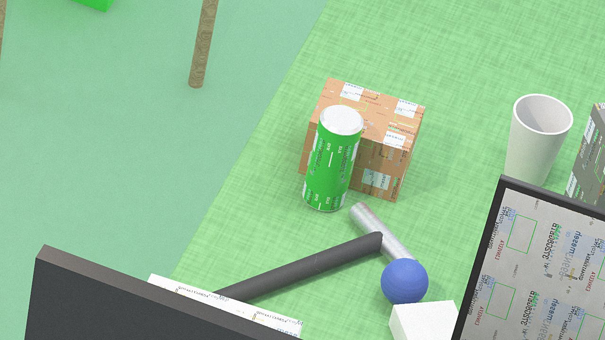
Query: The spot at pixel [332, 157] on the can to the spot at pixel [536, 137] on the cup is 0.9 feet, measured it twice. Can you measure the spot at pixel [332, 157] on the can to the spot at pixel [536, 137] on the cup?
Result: 0.9 feet
